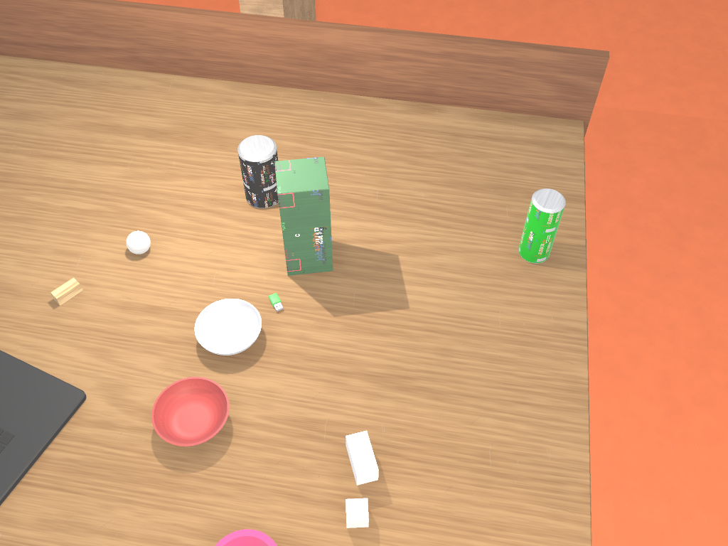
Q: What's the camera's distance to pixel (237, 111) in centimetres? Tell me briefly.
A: Its depth is about 150.8 centimetres.
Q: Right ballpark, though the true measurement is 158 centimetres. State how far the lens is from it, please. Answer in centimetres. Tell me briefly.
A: 158 centimetres, as you mentioned.
